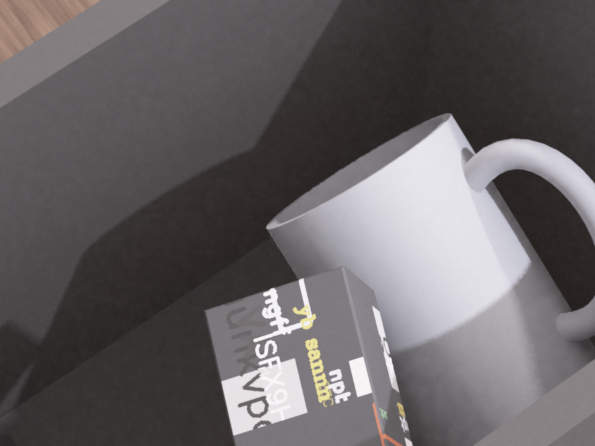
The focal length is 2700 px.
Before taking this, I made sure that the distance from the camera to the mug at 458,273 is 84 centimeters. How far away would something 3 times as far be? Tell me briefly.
That would be 252 centimeters.
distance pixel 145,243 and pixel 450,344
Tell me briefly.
I get 14.8 centimeters.
